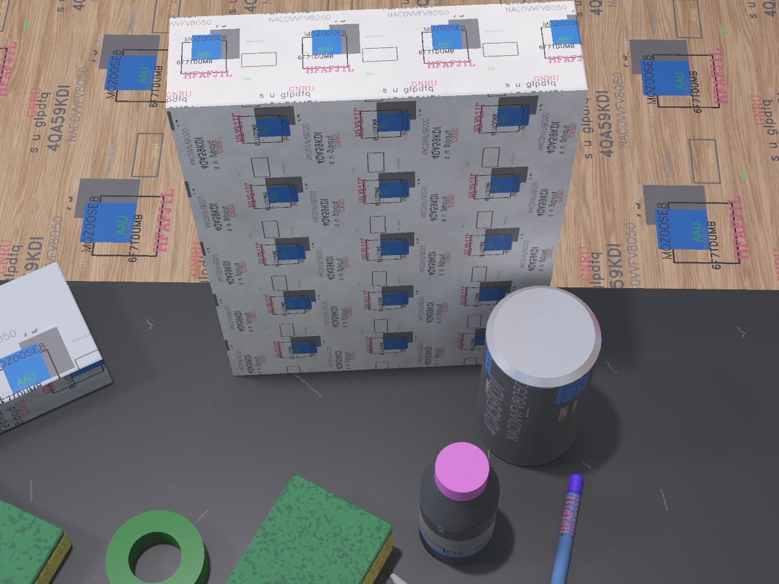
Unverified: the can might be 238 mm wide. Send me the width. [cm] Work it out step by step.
Depth ≈ 76.3 cm
Opposite edges: (482, 360), (588, 390)
Size in the image = √((588 − 482)² + (390 − 360)²) = 110 px
Focal length ≈ 1320 px
Actual size = depth × size in the image ÷ focal length = 76.3 × 110 ÷ 1320 = 6.4 cm
